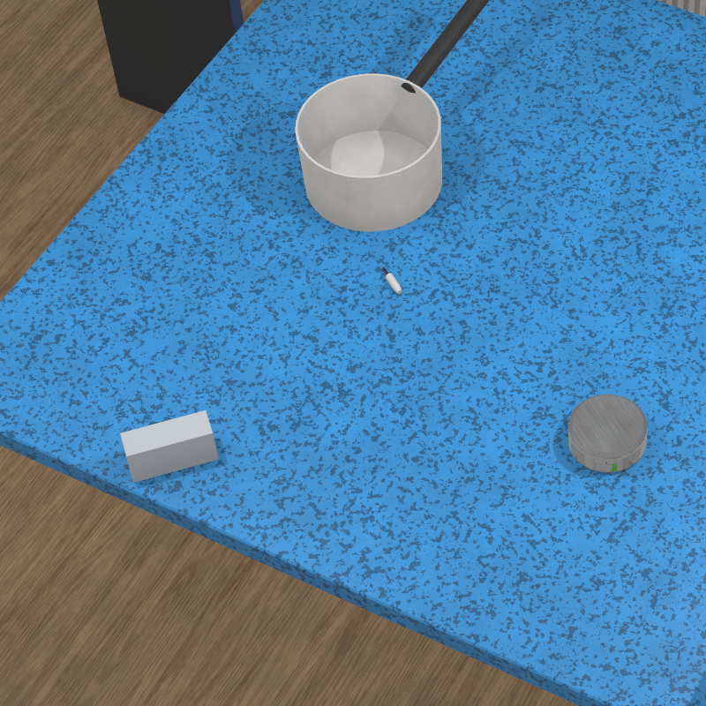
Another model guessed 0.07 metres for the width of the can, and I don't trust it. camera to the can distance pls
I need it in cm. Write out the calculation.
Real size ≈ 8.3 cm
Edge pixels: (568, 433), (646, 433)
Size in pixels = 646 − 568 = 78 px
Focal length ≈ 2060 px
Depth = focal length × real size ÷ size in pixels = 2060 × 8.3 ÷ 78 = 219.2 cm
